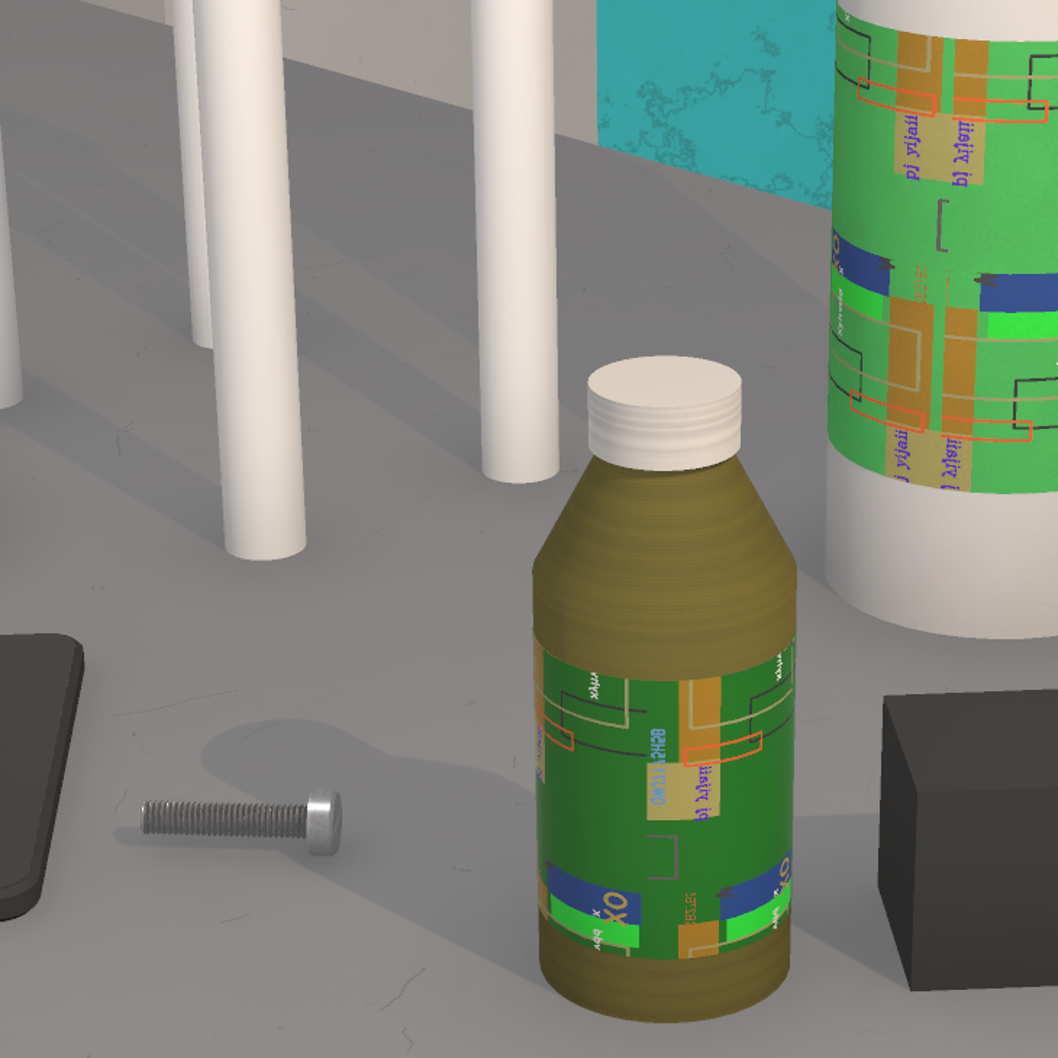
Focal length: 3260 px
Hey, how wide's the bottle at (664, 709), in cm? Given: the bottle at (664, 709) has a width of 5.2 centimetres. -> 5.2 centimetres.
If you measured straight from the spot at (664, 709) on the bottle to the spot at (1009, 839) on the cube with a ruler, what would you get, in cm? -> 8 centimetres.
